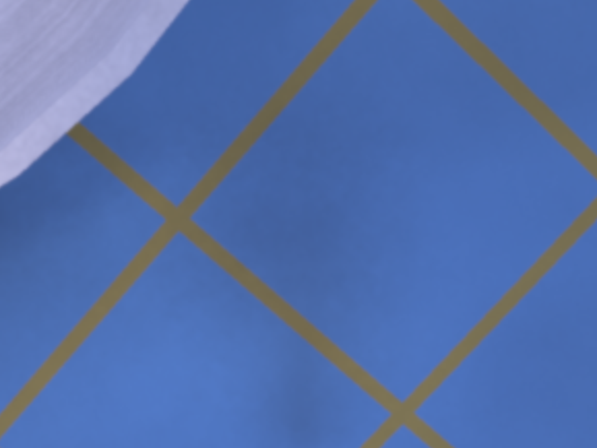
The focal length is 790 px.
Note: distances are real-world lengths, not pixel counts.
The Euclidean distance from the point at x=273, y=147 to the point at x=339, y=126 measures 0.5 inches.
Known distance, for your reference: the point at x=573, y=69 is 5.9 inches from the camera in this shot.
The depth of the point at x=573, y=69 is 5.9 inches.
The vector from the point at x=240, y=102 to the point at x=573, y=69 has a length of 2.3 inches.
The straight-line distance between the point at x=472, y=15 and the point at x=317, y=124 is 1.3 inches.
